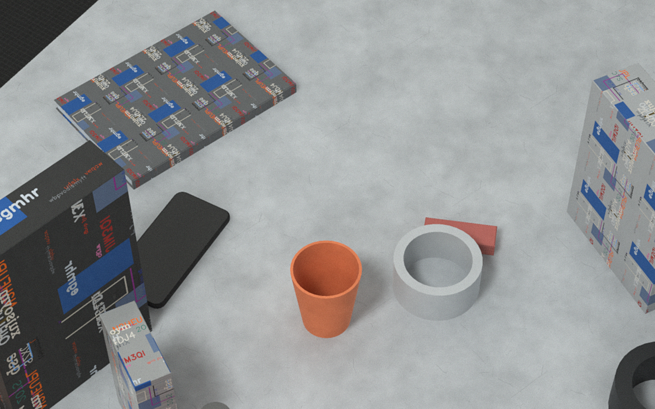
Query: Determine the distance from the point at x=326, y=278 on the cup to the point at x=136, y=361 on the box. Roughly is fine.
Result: I'd say 1 ft.
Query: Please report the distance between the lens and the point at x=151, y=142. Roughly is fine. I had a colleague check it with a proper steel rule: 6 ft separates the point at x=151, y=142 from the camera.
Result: Depth: 6 ft.
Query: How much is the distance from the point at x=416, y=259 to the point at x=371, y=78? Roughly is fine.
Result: 1 ft
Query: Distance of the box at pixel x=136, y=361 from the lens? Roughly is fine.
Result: It's 5 ft away.
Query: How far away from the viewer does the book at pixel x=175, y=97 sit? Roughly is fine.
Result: Depth: 6 ft.
